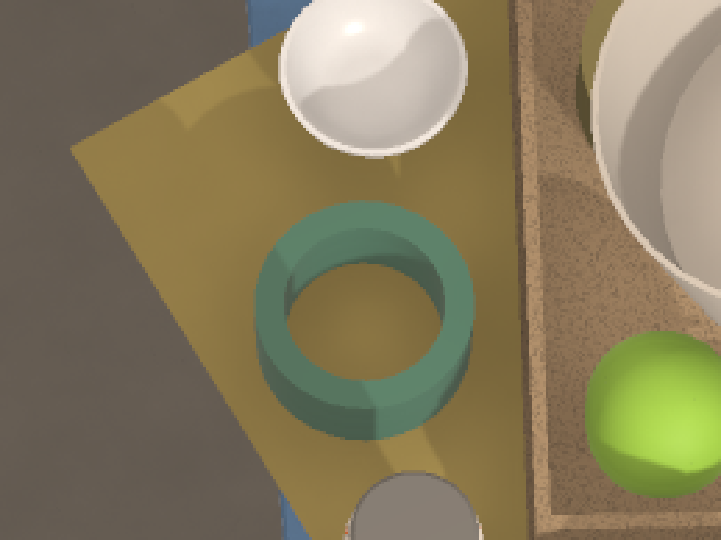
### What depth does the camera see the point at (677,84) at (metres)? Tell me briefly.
Close to 2.18 meters.

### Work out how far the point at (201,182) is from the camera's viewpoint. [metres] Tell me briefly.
It's 2.24 meters away.

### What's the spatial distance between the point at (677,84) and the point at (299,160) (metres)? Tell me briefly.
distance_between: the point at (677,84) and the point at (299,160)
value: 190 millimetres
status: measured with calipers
The answer is 0.19 meters.

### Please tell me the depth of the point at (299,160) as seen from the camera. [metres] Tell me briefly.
2.21 meters.

